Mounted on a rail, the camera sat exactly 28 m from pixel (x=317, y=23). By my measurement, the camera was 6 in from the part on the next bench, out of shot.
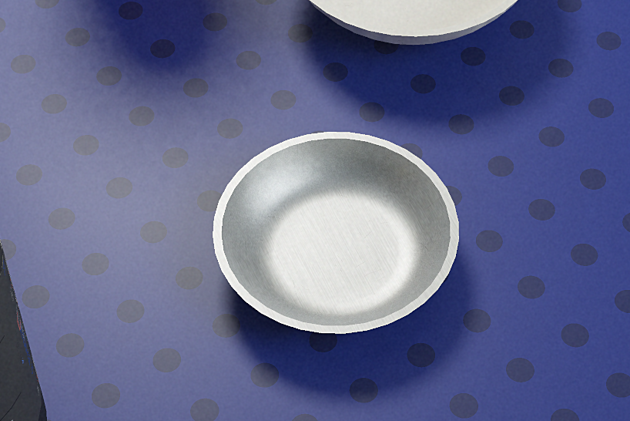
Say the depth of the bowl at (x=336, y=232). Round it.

25 in

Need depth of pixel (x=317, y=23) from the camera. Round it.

28 m can't be right. It looks like about 28 in.

